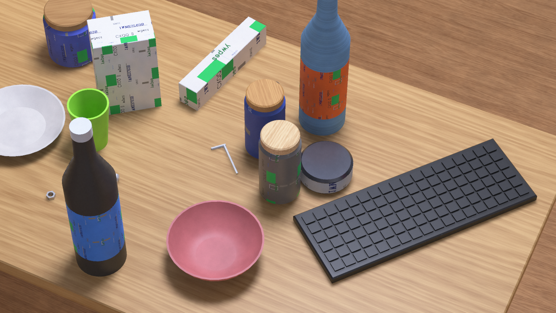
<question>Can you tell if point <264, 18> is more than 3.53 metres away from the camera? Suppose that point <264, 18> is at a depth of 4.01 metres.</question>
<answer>Yes.</answer>
